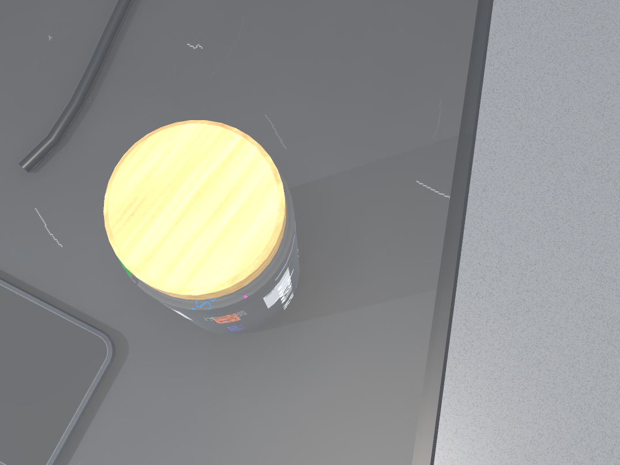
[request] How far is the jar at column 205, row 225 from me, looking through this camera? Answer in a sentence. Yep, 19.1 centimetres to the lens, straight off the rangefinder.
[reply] The camera is separated from the jar at column 205, row 225 by 19.1 centimetres.
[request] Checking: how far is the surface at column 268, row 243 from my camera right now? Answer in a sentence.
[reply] The distance between the lens and the surface at column 268, row 243 is 19 centimetres.
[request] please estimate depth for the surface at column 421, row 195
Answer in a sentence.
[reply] Seen from the camera, the surface at column 421, row 195 lies at a depth of 30.2 centimetres.
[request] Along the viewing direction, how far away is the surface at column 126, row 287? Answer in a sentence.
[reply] The distance between the lens and the surface at column 126, row 287 is 29.3 centimetres.
